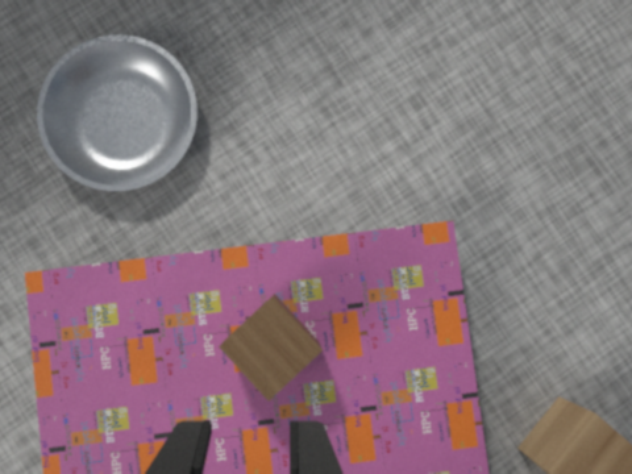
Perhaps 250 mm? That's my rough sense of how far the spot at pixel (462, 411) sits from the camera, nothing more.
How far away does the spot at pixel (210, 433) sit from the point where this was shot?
around 148 mm

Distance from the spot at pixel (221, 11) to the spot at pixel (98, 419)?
around 225 mm

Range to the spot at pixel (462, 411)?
around 275 mm

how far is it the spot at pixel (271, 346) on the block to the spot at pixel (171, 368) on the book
around 61 mm

